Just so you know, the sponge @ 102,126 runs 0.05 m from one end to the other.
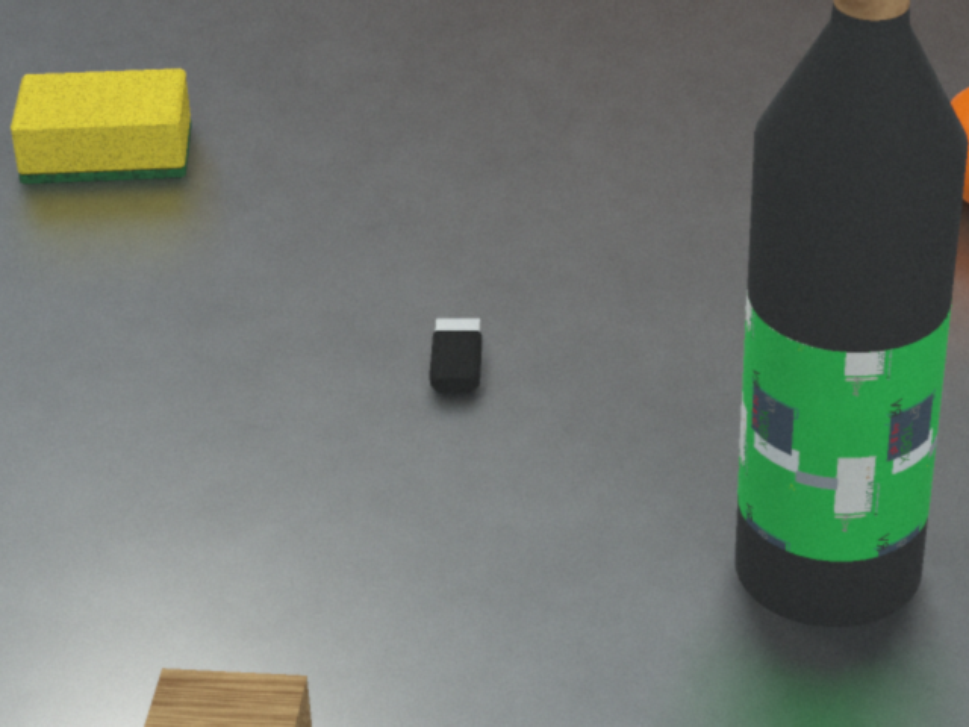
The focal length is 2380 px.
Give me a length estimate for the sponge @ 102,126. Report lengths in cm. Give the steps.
True size ≈ 5.0 cm (from the question)
No estimate is needed, so the answer is 5.0 cm.
